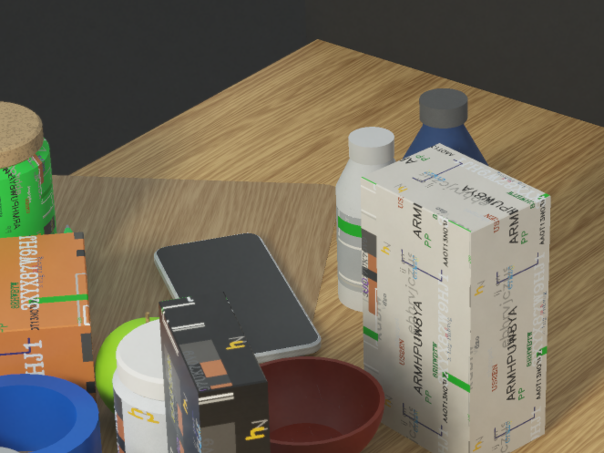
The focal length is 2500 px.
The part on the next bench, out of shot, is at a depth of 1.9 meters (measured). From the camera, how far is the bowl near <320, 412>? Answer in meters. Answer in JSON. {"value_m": 1.55}
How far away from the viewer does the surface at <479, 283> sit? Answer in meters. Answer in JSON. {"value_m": 1.44}
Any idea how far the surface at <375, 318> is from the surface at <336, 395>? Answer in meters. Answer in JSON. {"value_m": 0.06}
